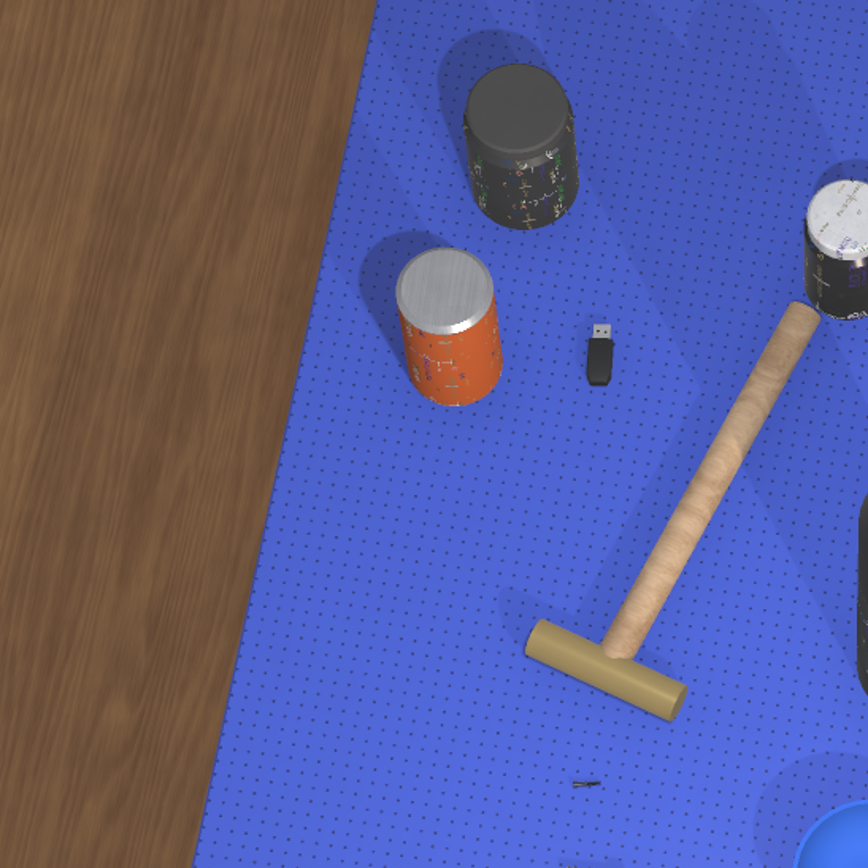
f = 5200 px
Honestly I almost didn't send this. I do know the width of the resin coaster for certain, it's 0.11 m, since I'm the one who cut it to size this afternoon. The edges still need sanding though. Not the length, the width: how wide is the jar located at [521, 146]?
0.07 m.
